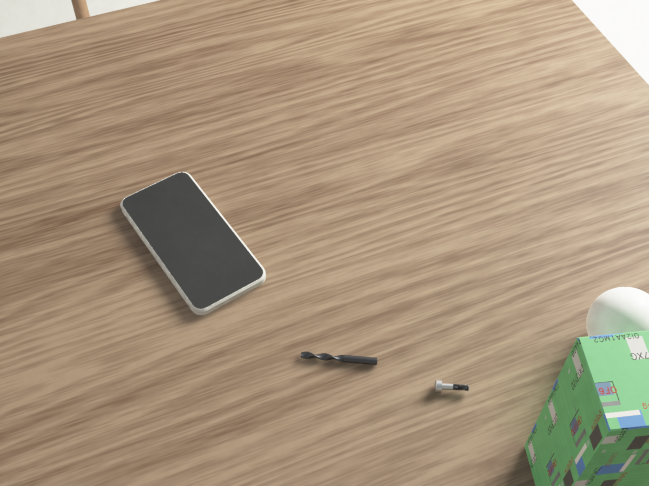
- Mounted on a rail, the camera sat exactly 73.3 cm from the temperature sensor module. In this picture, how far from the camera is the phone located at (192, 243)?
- 73.4 cm.
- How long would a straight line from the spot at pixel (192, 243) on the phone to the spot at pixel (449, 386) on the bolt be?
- 24.4 cm.
